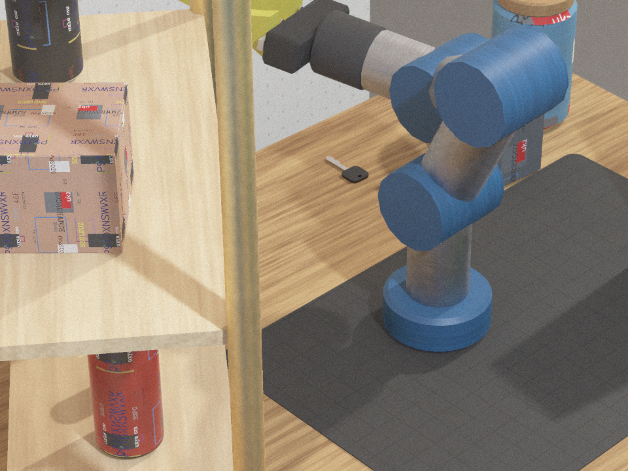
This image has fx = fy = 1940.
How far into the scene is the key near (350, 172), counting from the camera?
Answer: 1.8 m.
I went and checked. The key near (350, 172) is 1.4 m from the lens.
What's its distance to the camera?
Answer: 1.4 m.
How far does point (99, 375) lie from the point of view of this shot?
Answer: 1.1 m.
